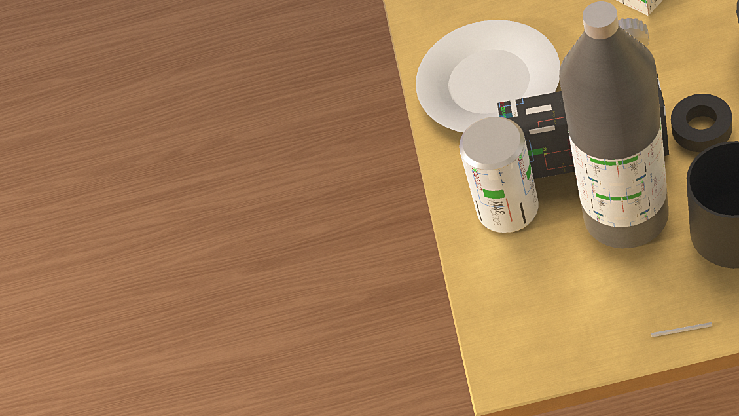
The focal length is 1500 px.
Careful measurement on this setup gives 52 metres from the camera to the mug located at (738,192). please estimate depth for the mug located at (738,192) About 1.53 metres, going by the photo. Is 52 metres a typo?
